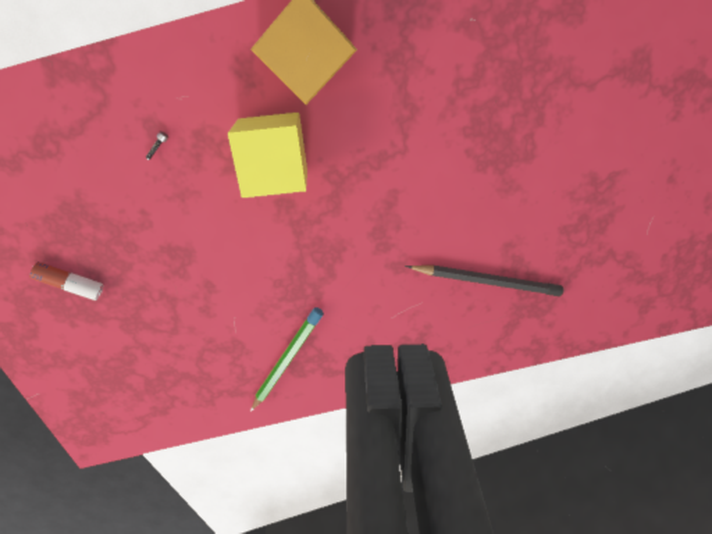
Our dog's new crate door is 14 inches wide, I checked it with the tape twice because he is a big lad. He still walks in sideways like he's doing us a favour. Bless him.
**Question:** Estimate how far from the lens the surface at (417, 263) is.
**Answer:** around 16 inches

